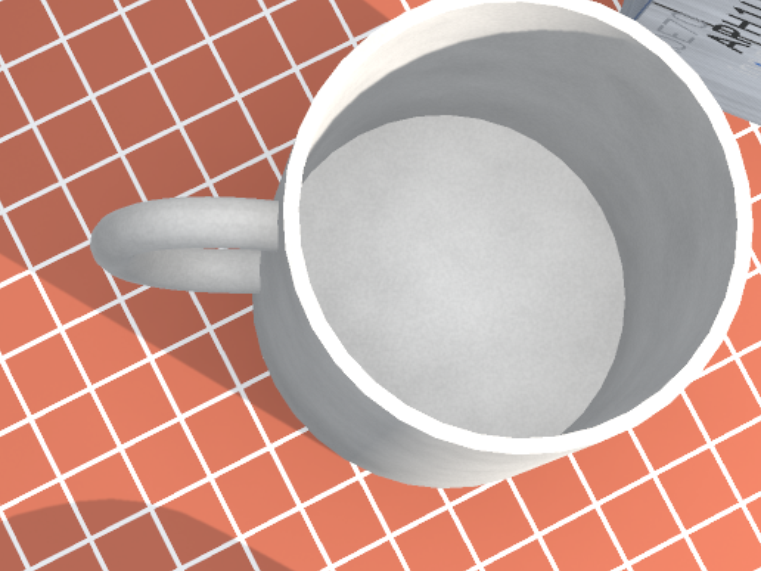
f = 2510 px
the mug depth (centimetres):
58.4
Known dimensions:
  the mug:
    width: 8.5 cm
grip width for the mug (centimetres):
8.5
